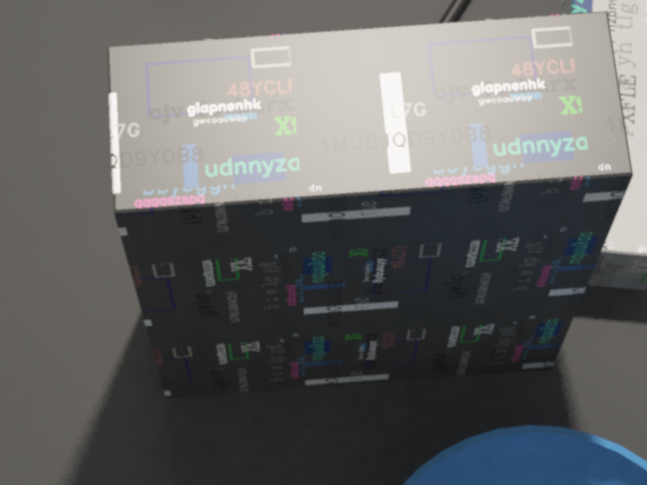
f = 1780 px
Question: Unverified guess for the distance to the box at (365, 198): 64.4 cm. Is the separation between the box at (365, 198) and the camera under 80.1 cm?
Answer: yep

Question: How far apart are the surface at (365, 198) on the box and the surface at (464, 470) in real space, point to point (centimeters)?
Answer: 19.1 cm

